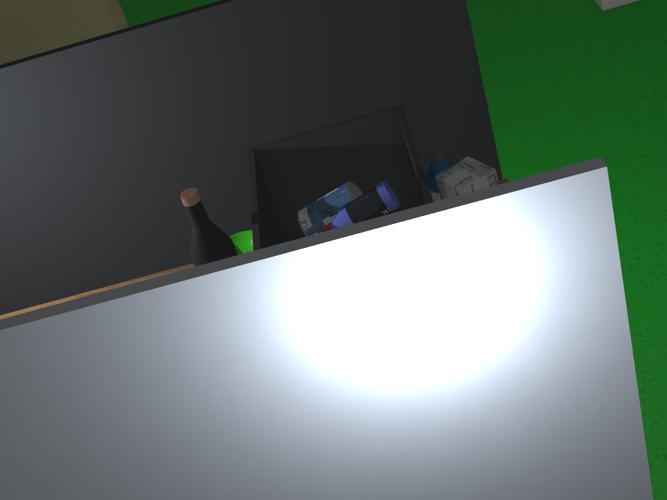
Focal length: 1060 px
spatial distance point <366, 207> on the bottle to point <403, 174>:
0.32 meters
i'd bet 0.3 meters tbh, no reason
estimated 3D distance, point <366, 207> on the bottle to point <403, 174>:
0.32 meters
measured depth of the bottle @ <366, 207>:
1.74 meters
